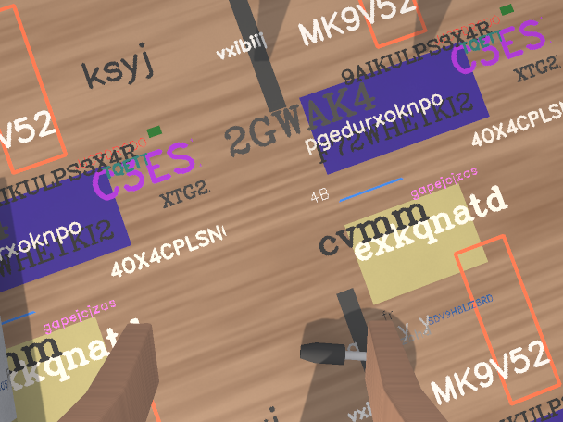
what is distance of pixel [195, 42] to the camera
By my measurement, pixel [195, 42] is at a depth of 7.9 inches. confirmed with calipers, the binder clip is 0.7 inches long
7.9 inches

